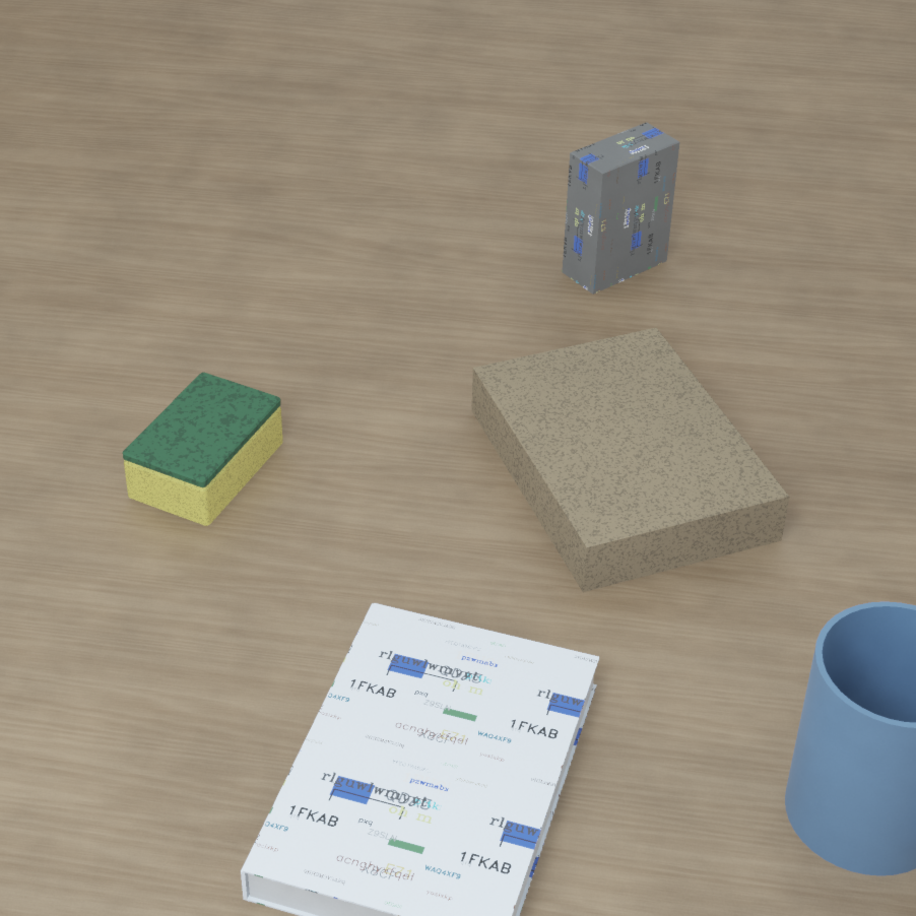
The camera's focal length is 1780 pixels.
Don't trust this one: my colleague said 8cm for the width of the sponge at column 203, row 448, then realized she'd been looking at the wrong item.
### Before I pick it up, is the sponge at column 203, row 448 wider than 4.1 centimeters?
yes

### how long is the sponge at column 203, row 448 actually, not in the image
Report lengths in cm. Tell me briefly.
Estimated 9.3 centimeters.

